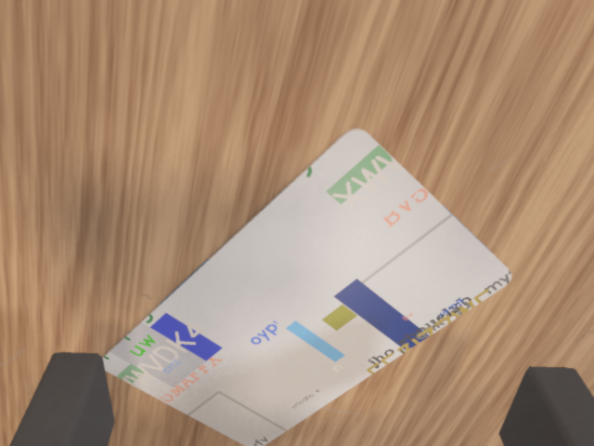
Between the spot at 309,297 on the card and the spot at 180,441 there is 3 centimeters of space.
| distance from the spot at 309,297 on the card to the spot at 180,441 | 3 centimeters |
